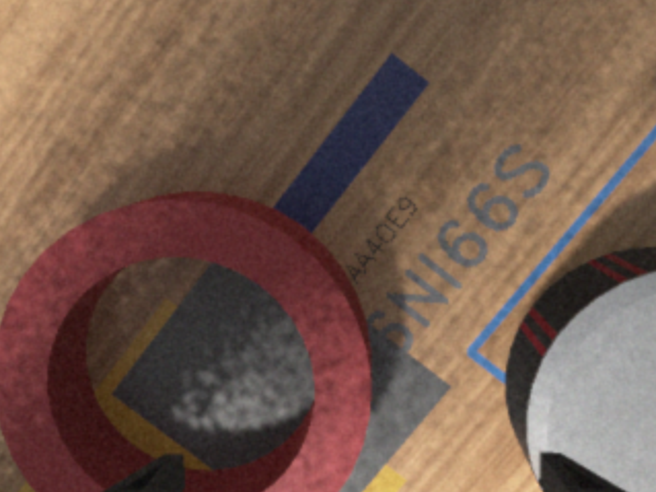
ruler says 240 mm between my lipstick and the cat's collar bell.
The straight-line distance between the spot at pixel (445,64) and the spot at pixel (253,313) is 97 mm.
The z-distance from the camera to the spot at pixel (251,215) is 167 mm.
